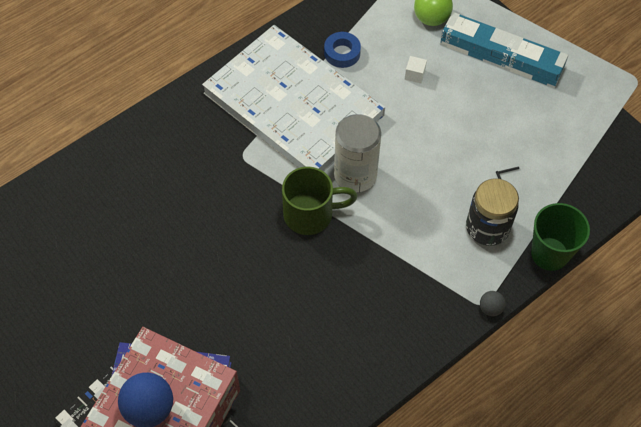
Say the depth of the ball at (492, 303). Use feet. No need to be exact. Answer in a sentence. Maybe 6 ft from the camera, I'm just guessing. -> The distance from the camera to the ball at (492, 303) is 5 ft.
